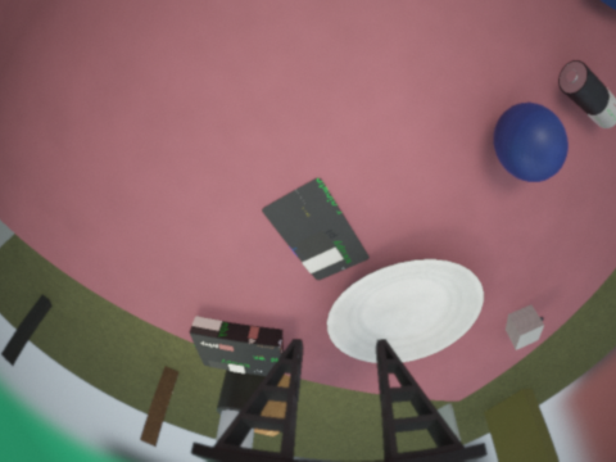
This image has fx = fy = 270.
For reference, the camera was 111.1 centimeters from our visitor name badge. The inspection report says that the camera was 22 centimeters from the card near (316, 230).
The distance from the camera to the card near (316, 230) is 22 centimeters.
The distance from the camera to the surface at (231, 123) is 17.9 centimeters.
